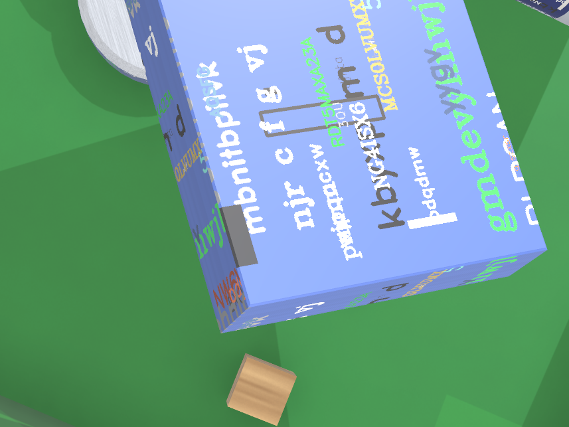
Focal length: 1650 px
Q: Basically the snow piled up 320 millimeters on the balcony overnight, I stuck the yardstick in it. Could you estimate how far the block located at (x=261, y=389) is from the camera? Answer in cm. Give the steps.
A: Physical span ≈ 2.7 cm
Endpoints: (235, 379), (286, 399)
Apparent span = √((286 - 235)² + (399 - 379)²) = 55 px
Depth = focal length × physical span / apparent span = 1650 × 2.7 / 55 = 81.0 cm
